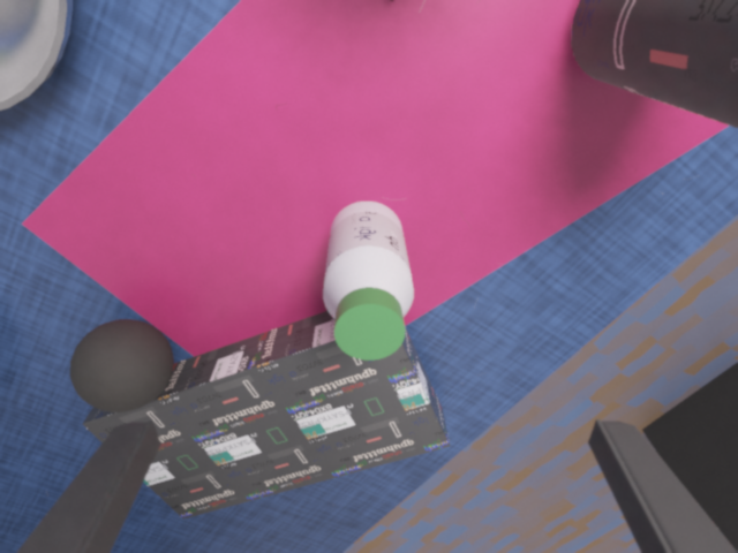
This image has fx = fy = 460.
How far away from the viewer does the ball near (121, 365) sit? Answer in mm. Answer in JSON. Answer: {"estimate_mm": 262}
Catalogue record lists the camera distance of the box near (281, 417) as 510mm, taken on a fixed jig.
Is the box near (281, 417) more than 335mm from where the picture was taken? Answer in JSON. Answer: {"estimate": true}
